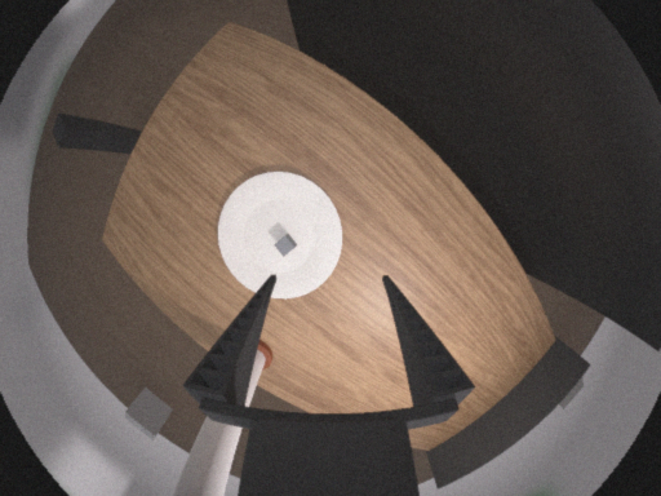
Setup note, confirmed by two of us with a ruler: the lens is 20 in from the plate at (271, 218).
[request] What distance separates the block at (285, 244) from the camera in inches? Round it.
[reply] Approximately 19 in
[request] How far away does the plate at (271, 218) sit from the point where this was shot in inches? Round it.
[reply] 20 in
